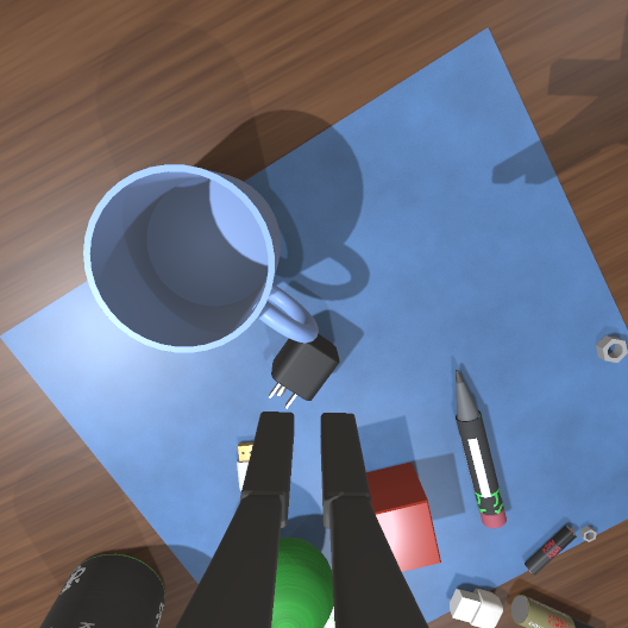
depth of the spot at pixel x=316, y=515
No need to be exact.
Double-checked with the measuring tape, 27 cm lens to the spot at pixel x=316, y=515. 27 cm
